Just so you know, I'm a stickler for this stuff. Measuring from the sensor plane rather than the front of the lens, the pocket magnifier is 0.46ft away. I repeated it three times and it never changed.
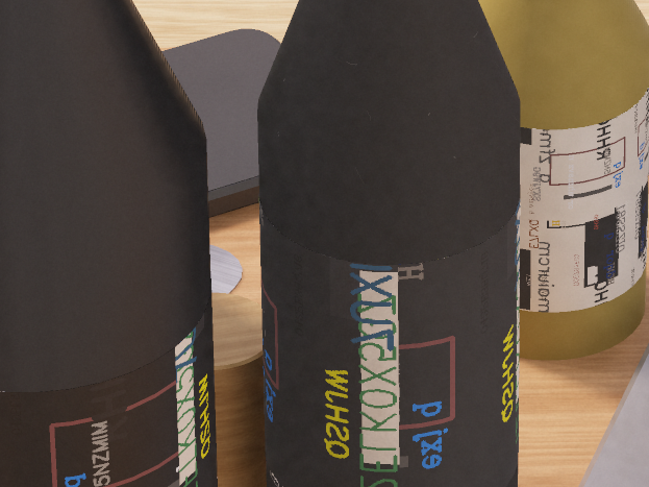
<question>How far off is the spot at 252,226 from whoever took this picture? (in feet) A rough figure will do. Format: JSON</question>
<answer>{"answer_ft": 5}</answer>
